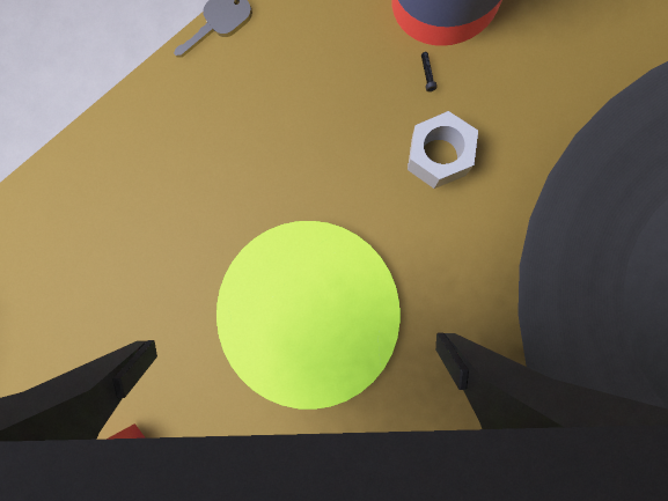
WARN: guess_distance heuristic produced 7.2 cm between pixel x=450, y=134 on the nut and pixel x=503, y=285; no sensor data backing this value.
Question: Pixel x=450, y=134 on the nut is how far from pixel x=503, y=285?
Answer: Around 8.6 cm

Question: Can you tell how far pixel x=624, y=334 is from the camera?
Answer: Around 18 cm

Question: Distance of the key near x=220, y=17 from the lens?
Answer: Around 22.9 cm

